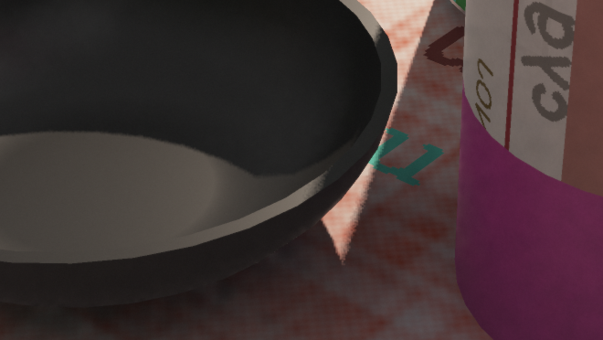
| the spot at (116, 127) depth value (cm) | 35.3 |
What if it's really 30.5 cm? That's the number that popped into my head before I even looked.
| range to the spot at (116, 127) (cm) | 35.3 |
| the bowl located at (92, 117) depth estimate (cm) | 35.6 |
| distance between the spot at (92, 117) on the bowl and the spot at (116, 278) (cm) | 8.3 |
